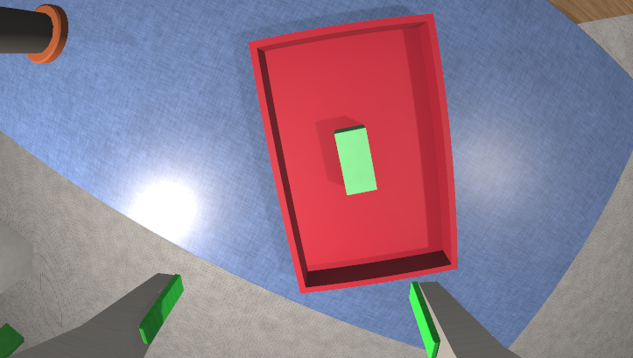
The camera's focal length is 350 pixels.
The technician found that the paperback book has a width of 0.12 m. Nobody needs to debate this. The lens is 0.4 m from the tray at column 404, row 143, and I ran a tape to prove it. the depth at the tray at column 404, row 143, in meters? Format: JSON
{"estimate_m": 0.4}
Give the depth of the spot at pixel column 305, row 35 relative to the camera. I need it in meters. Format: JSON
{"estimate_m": 0.336}
